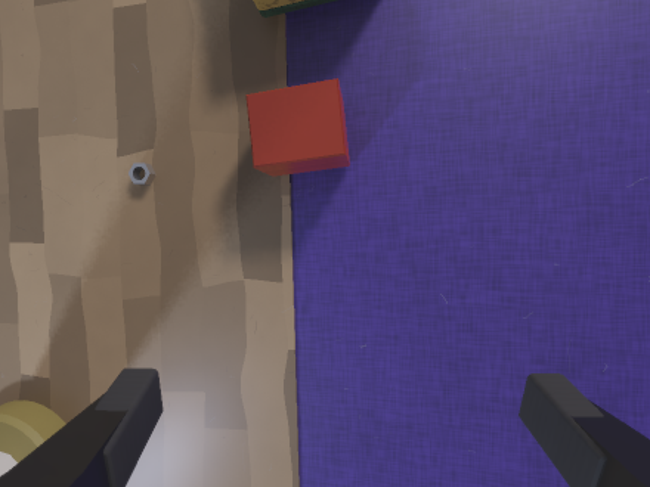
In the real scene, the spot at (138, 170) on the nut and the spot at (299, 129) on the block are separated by 11.5 cm, point to point.
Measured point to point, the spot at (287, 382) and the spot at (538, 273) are 15.2 cm apart.
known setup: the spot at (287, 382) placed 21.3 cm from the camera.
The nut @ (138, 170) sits 21.3 cm from the camera.
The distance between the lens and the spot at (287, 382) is 21.3 cm.
